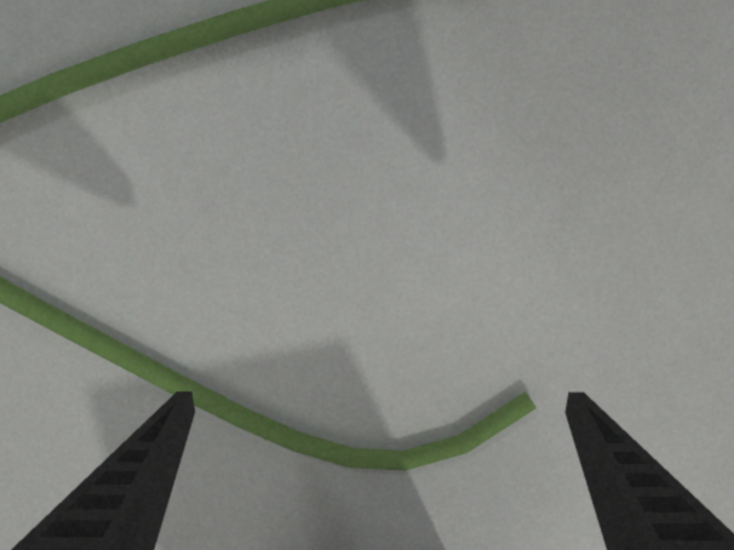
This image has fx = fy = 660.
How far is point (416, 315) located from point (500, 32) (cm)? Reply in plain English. Measured in 3D, the distance from point (416, 315) to point (500, 32) is 8 centimetres.
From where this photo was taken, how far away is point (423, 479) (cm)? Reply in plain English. The range from the camera to point (423, 479) is 20.4 centimetres.
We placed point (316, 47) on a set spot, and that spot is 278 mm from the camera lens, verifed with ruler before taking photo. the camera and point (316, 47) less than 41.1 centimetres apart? yes
